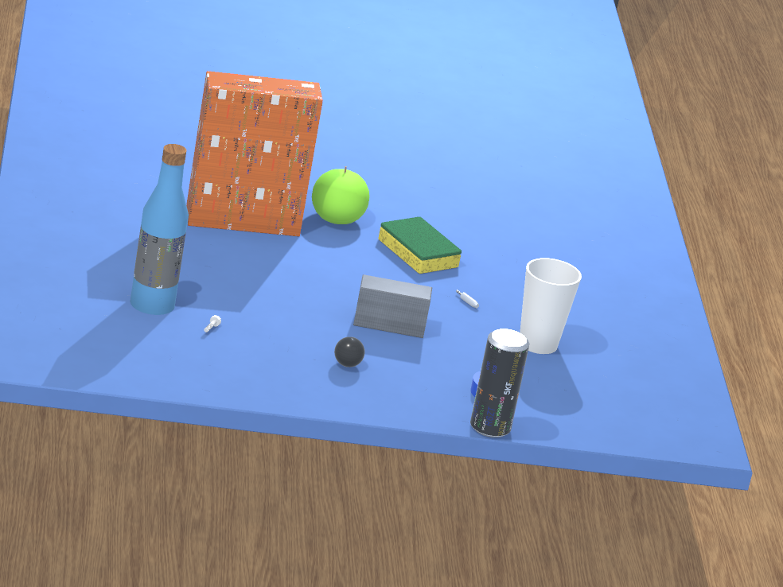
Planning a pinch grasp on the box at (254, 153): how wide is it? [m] 0.16 meters
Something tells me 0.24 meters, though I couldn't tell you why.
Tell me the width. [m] 0.16 meters
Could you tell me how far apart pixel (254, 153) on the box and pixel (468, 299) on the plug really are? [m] 0.36 meters
